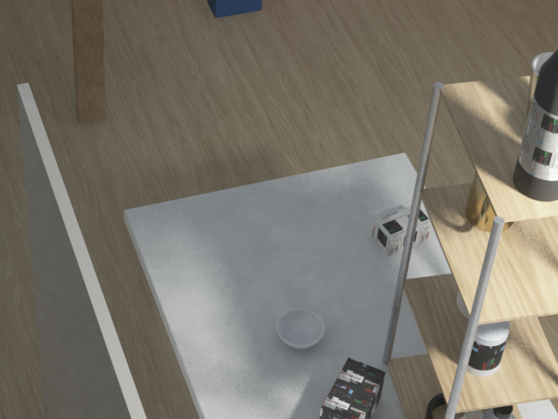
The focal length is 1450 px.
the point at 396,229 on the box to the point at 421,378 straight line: 0.3 m
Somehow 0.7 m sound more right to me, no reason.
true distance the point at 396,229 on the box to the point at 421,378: 0.3 m
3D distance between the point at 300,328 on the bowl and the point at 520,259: 0.6 m
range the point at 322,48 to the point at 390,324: 1.7 m
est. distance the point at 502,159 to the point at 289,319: 0.7 m
